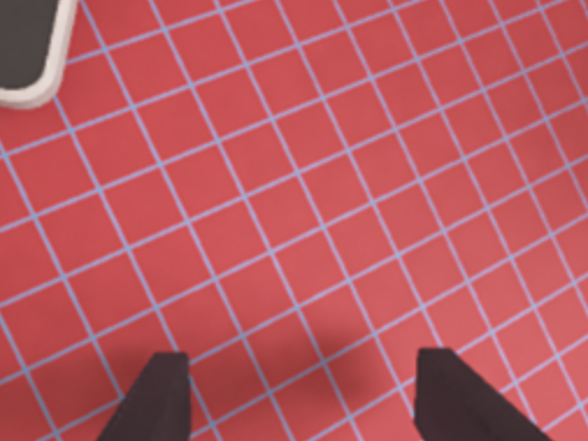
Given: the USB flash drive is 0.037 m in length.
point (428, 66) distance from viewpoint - 0.146 m
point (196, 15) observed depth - 0.129 m
